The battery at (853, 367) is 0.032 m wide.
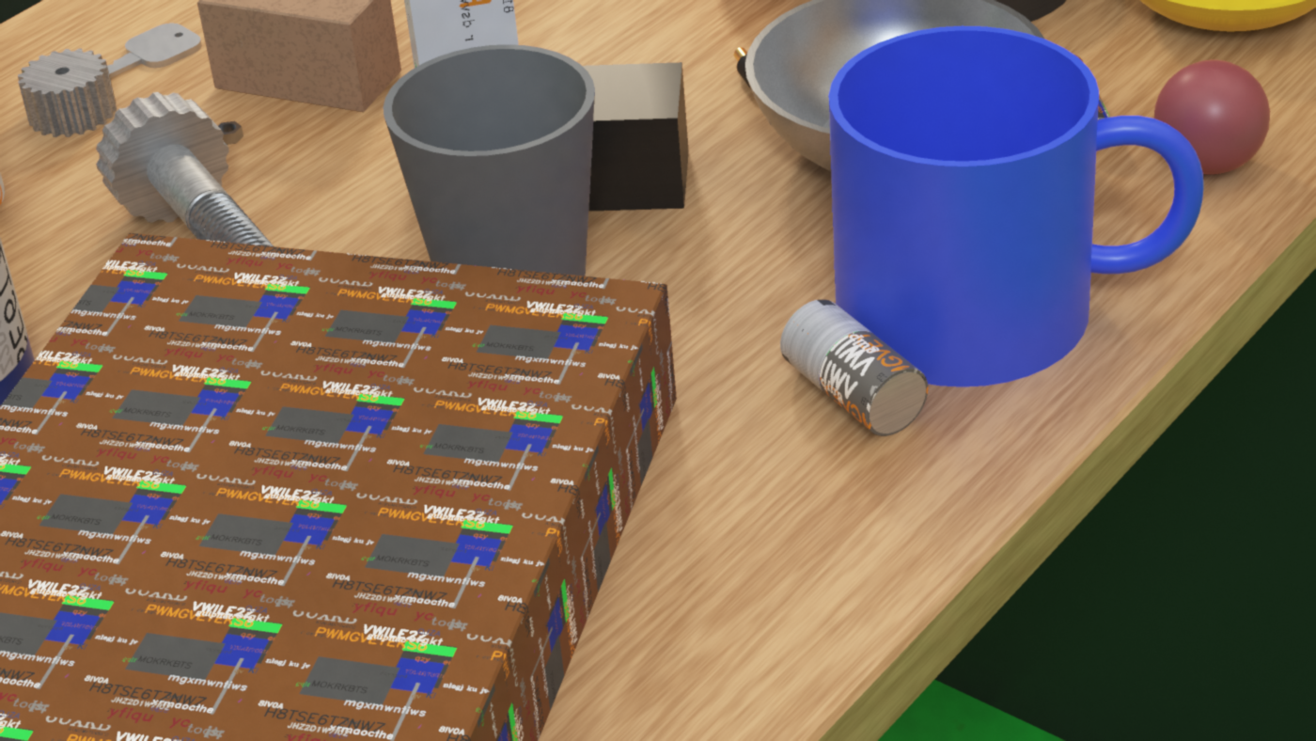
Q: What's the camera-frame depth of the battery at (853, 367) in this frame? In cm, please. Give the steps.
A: True span = 3.2 cm (from the question)
Edge pixels: (829, 396), (877, 338)
Apparent span = sqrt((877 - 829)**2 + (396 - 338)**2) = 75 px
Focal length ~ 2460 px
Depth = focal length * true span / apparent span = 2460 * 3.2 / 75 = 105.0 cm
